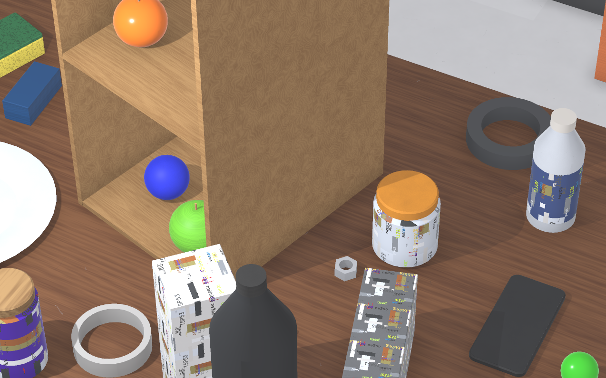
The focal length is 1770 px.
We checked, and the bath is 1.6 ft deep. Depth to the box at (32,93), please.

7.6 ft

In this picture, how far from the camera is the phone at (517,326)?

6.8 ft

